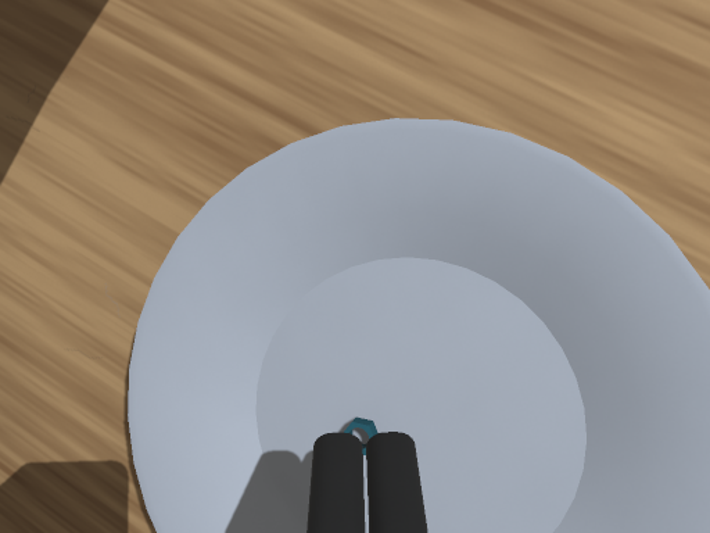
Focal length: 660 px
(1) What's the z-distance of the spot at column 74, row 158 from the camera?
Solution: I'd say 0.235 m.
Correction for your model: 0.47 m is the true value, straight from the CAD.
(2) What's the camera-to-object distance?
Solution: 0.47 m.
